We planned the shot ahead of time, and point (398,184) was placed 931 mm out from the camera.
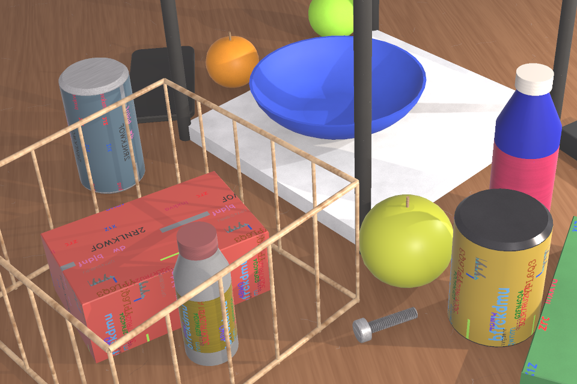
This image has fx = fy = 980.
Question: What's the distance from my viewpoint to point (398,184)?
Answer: 931 mm

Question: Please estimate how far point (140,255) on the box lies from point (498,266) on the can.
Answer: 284 mm

